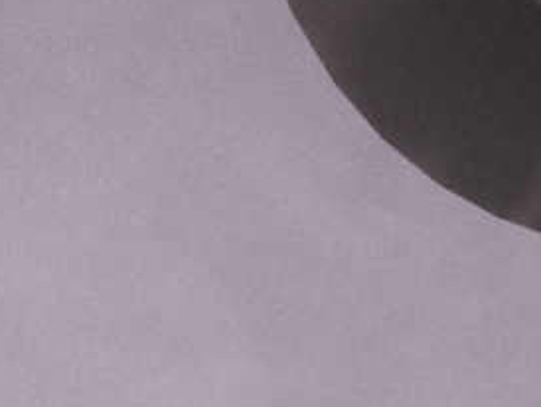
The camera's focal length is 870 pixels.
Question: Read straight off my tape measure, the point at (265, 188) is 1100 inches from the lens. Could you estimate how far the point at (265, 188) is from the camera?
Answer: It looks closer to 6.8 inches, so I'd double-check that 1100 inches.

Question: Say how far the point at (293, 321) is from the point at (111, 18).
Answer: 2.8 inches.

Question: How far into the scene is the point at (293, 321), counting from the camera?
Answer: 7.4 inches.

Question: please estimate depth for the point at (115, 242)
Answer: 7.2 inches.

